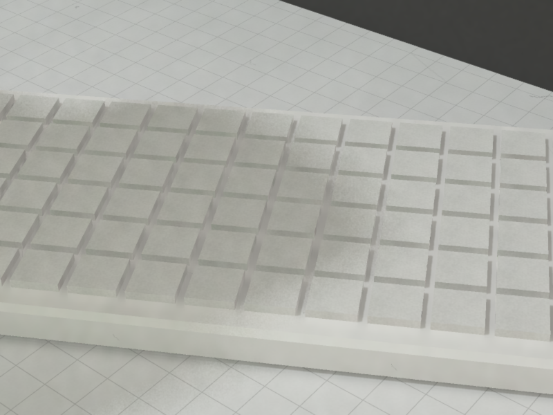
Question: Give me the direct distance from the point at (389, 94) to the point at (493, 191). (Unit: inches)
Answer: 3.8 inches

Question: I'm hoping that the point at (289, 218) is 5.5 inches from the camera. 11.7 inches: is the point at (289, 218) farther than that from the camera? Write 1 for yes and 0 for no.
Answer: 1

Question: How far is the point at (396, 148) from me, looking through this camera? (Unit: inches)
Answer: 16.3 inches

